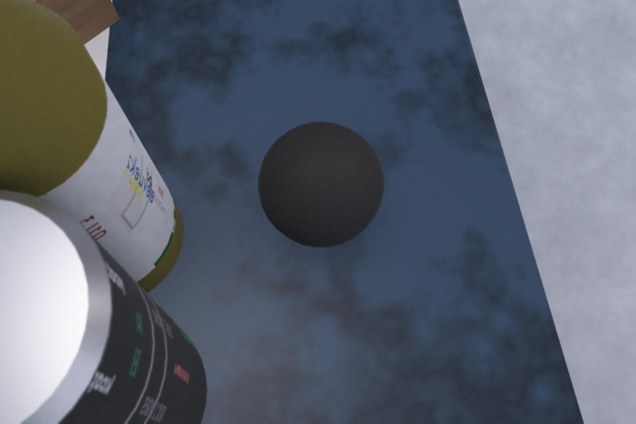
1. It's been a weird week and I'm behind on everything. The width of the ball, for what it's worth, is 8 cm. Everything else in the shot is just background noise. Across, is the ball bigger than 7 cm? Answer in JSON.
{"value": true}
